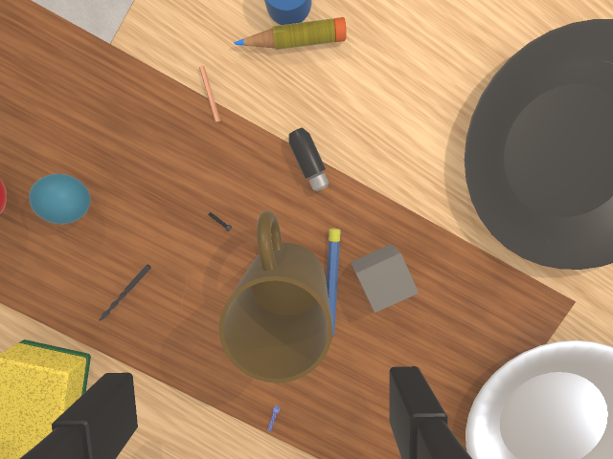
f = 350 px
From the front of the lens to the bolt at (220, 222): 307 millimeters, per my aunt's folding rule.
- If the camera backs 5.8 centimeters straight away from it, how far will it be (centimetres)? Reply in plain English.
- Going by the figure you gave, it's 36.5 centimeters.
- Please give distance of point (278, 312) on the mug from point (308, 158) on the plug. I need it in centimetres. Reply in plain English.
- Going straight from point (278, 312) on the mug to point (308, 158) on the plug covers 14.2 centimeters.
